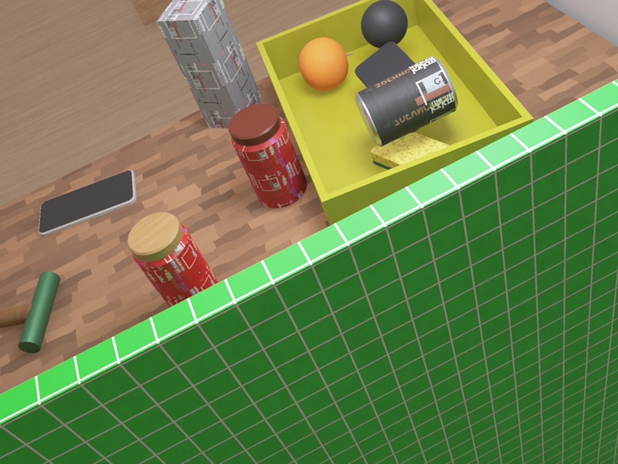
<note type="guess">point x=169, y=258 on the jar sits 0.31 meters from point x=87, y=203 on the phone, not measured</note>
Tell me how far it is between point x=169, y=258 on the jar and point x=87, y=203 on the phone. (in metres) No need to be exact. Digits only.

0.34

